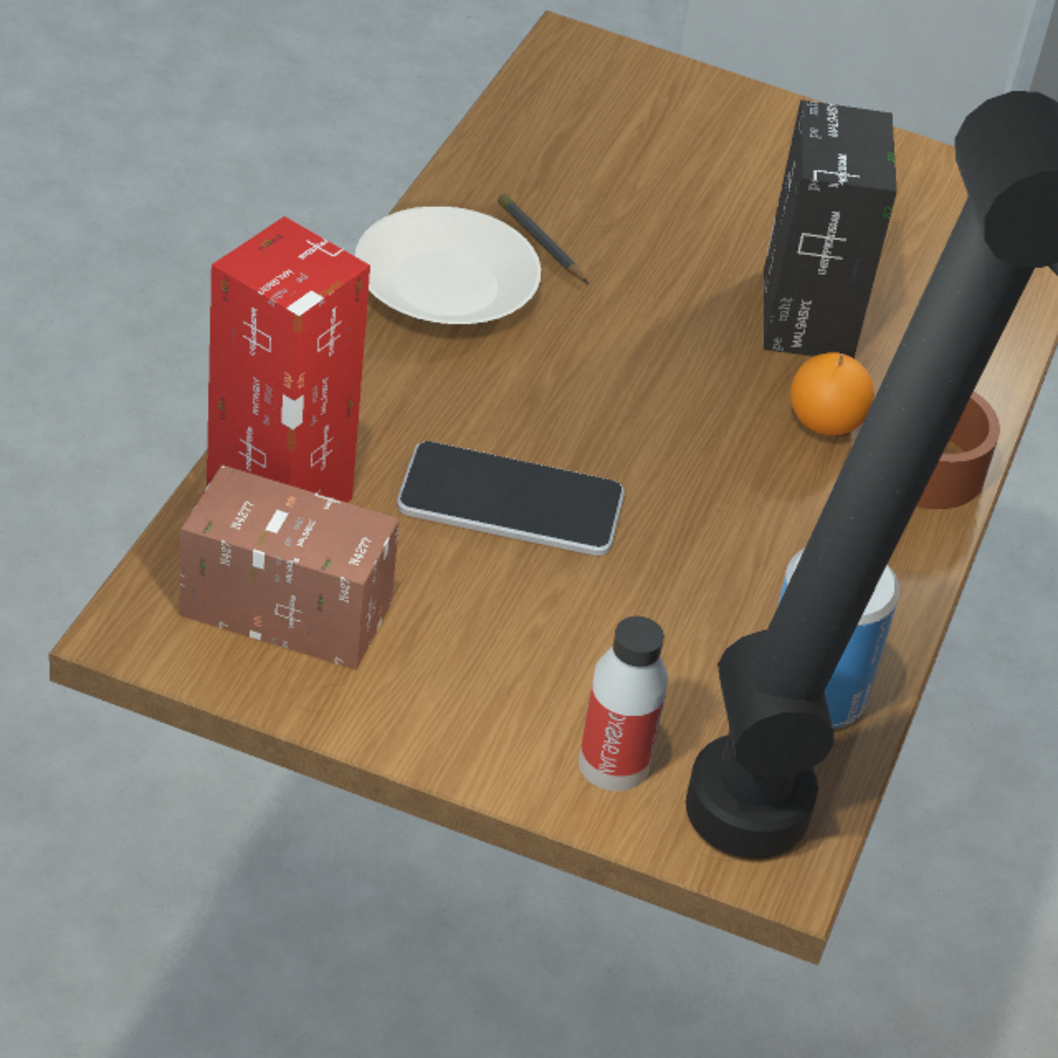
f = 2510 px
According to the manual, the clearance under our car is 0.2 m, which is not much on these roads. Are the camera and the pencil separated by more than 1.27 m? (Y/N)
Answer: Y.
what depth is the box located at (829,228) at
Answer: 1.84 m.
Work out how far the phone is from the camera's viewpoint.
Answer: 1.75 m.
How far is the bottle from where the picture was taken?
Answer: 1.53 m.
